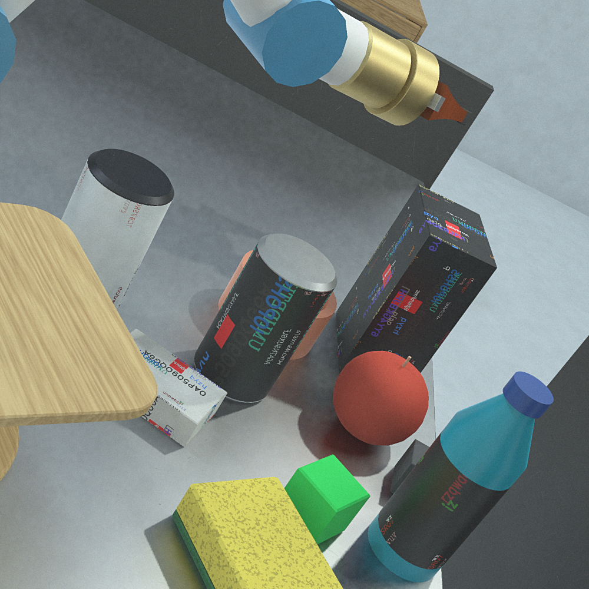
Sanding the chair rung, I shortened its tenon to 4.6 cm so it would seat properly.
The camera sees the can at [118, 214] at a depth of 66.8 cm.
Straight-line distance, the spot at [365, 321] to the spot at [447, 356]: 172 cm.
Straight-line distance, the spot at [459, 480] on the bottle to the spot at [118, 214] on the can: 29.4 cm.
